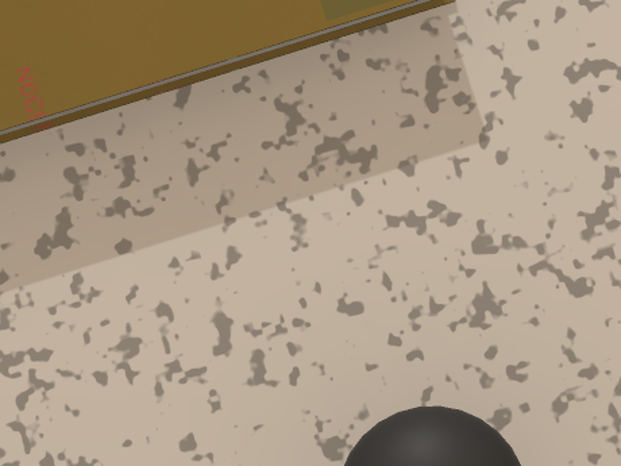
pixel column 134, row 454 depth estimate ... 29.1 inches
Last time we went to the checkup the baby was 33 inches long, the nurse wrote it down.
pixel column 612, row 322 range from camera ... 29.1 inches
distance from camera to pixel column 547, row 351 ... 29.1 inches
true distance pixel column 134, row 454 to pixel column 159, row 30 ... 3.2 inches
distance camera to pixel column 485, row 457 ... 27.8 inches
